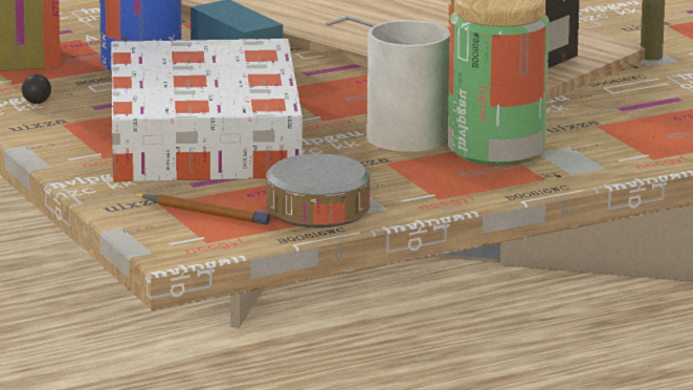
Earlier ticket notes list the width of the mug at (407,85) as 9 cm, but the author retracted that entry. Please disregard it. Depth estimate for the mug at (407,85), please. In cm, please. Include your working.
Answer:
Real span ~ 7.0 cm
Endpoints: (367, 85), (448, 85)
Span in the image = 448 - 367 = 81 px
Focal length ~ 3070 px
Depth = focal length * real span / span in the image = 3070 * 7.0 / 81 = 265.3 cm
